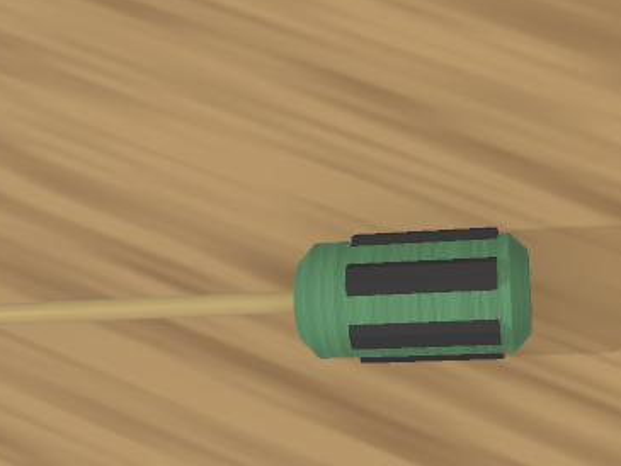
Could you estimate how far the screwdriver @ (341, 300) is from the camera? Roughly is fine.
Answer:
about 0.17m
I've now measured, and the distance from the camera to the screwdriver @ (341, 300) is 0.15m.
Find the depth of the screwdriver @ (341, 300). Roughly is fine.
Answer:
0.15m
